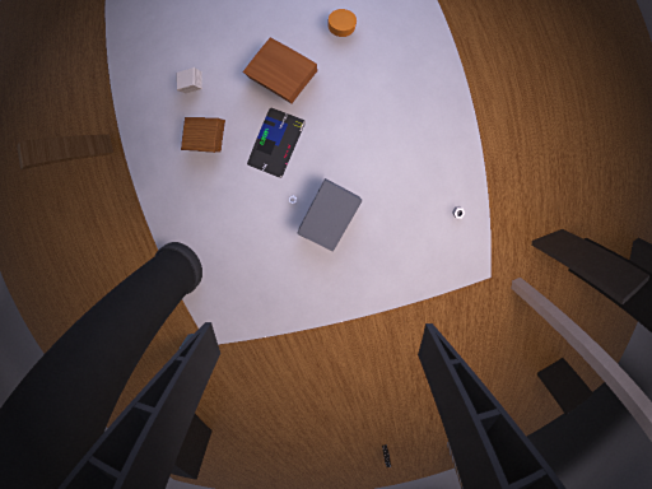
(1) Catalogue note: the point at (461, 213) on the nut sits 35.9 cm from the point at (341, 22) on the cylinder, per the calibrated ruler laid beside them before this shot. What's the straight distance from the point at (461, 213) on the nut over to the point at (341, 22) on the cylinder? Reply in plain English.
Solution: It comes to 35.9 cm.
